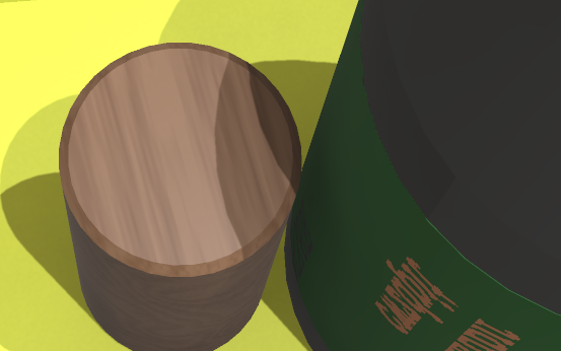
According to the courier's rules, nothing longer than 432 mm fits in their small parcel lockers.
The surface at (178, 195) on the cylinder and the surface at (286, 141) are 16 mm apart.
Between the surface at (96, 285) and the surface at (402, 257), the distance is 67 mm.
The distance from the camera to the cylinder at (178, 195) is 236 mm.
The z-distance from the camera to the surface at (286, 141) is 239 mm.
